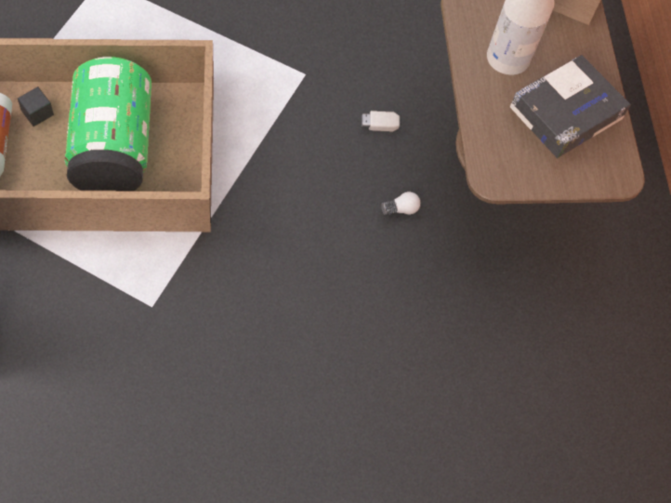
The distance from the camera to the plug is 118 cm.
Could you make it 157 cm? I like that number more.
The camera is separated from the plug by 118 cm.
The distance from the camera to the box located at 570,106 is 102 cm.
